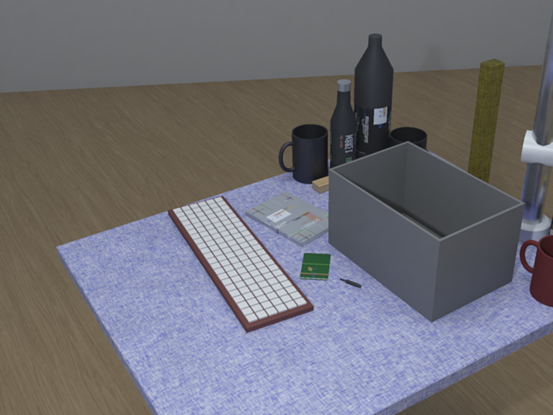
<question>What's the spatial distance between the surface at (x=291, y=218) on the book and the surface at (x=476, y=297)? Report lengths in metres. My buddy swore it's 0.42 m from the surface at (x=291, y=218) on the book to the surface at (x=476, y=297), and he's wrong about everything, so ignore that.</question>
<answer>0.43 m</answer>
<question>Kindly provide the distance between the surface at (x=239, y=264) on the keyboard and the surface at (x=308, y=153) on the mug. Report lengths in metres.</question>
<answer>0.37 m</answer>
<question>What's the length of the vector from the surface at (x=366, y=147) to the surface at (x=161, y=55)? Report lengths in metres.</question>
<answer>3.02 m</answer>
